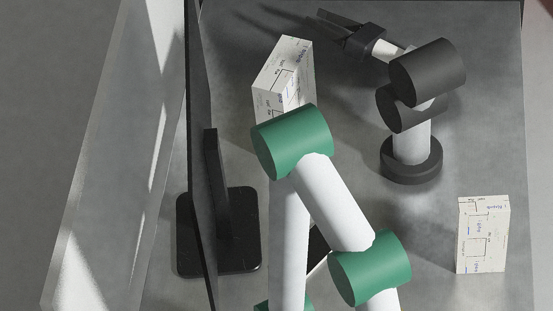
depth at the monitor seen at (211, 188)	2.35 meters.
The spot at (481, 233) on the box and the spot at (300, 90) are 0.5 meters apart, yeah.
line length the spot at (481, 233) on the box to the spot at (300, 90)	0.5 meters.
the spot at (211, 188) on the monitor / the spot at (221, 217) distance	0.08 meters.
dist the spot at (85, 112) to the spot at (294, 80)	1.27 meters.
